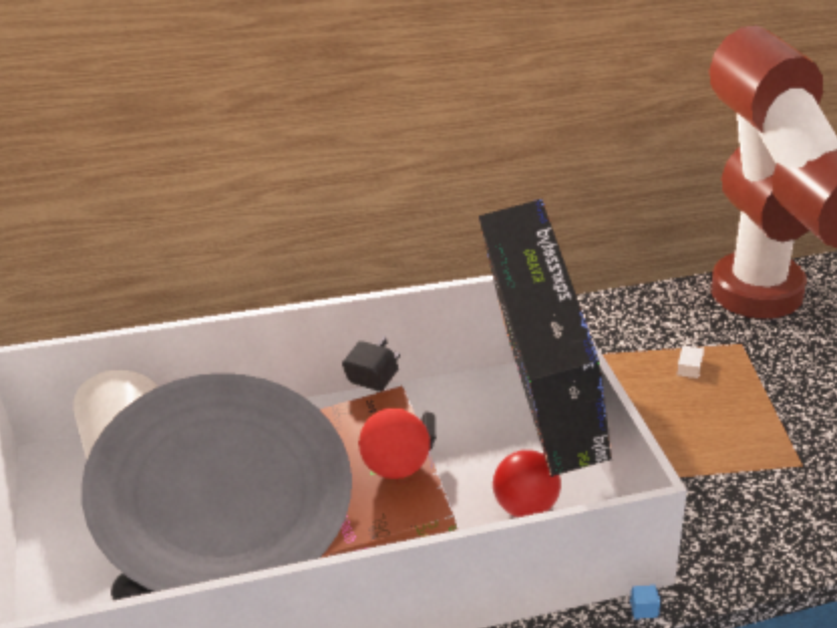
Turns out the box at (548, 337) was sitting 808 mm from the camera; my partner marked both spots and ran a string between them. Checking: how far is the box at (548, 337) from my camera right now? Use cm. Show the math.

Depth = 80.8 cm (from the question)
No estimate is needed, so the answer is 80.8 cm.
